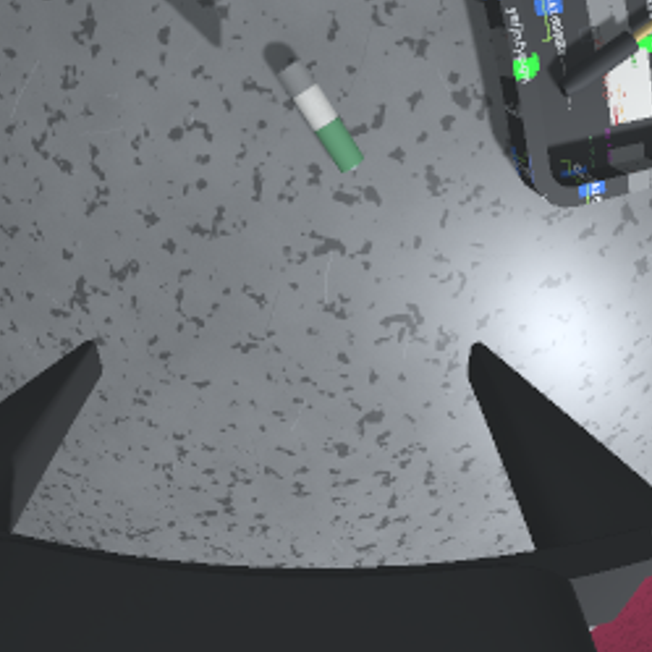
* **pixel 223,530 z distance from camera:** 30cm
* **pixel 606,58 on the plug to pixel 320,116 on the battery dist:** 11.2cm
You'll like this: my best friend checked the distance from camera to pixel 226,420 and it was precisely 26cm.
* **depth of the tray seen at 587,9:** 16cm
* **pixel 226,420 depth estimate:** 26cm
